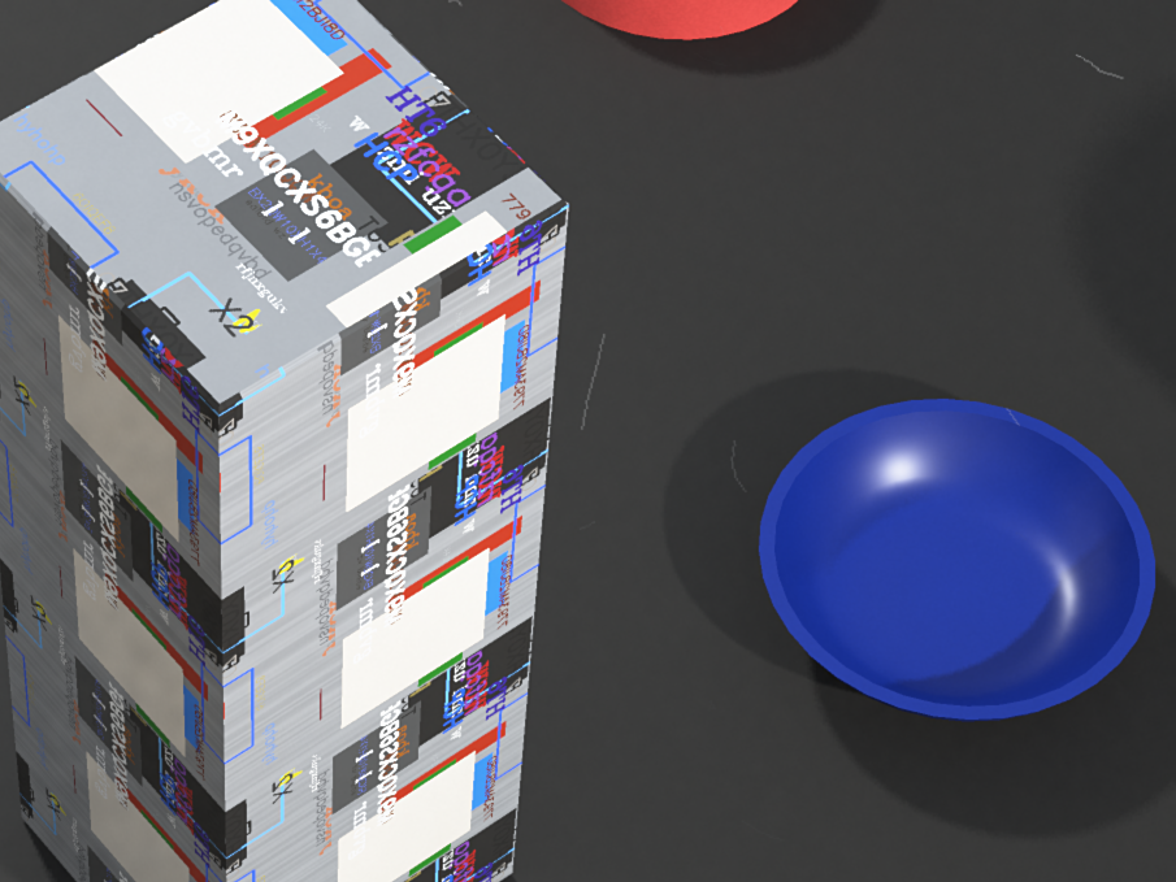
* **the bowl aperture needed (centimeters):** 8
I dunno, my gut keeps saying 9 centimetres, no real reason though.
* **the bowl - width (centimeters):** 8
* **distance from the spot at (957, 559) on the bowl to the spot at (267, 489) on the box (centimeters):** 24
